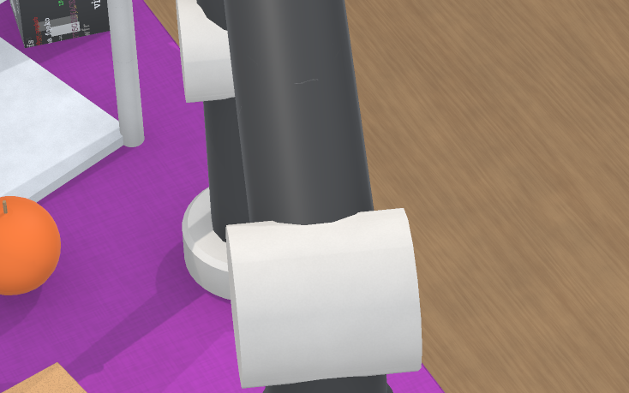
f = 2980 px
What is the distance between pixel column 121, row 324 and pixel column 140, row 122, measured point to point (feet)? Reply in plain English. It's about 0.6 feet.
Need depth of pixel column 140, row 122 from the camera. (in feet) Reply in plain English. Depth: 7 feet.
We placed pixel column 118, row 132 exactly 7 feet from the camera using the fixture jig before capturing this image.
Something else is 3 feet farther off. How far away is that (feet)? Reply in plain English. It works out to 10 feet.
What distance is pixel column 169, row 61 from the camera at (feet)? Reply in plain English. The depth is 7.2 feet.
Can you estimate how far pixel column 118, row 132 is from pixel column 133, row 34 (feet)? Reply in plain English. It comes to 0.3 feet.
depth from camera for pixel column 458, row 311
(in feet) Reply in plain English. Depth: 10.3 feet.
